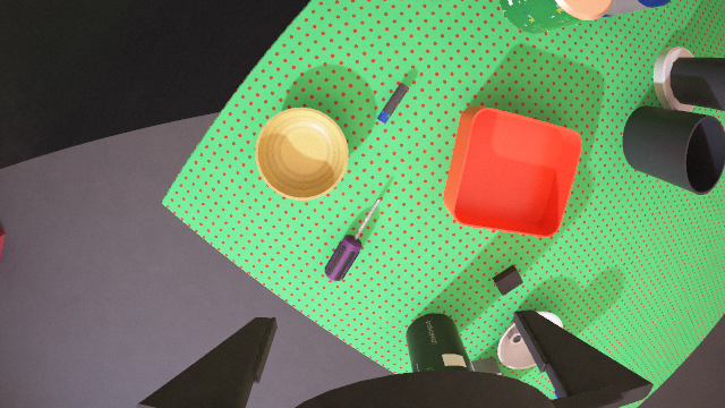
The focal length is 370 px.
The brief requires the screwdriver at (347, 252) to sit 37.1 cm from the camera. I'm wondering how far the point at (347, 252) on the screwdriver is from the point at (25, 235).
159.7 cm
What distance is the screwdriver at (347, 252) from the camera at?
38.7 cm
